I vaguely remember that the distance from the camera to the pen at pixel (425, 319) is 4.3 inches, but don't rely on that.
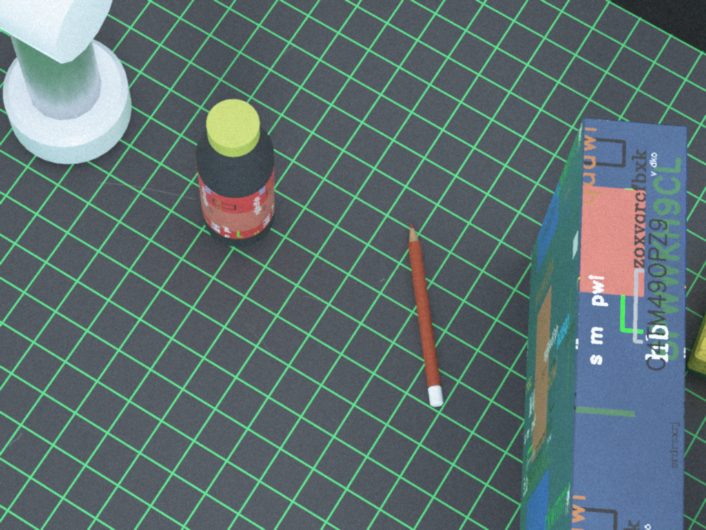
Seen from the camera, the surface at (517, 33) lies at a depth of 45.8 inches.
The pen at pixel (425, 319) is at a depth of 42.7 inches.
